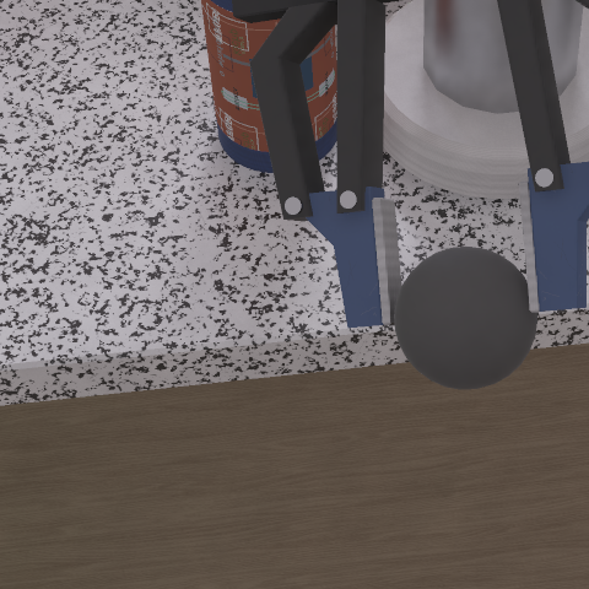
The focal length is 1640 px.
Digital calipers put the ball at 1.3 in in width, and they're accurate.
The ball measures 1.3 in across.
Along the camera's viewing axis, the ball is 15.1 in out.
